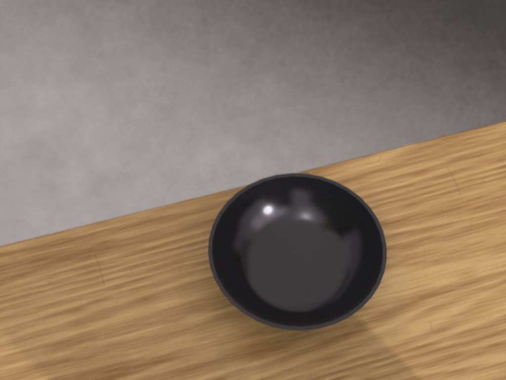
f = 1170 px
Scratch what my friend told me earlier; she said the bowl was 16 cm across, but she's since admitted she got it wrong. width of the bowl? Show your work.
Depth ≈ 88.2 cm
Opposite edges: (208, 252), (386, 252)
Size in the image = 386 - 208 = 178 px
Physical size = depth · size in the image / focal length = 88.2 · 178 / 1170 = 13.4 cm
